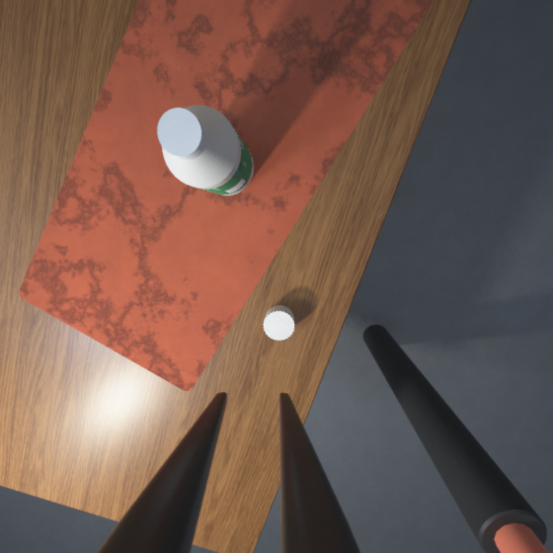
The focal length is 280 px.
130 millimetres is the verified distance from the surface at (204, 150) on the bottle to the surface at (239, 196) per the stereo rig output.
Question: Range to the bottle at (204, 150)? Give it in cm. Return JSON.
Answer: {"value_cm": 21.3}

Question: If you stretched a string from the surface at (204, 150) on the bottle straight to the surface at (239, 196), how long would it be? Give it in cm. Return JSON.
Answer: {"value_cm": 13}

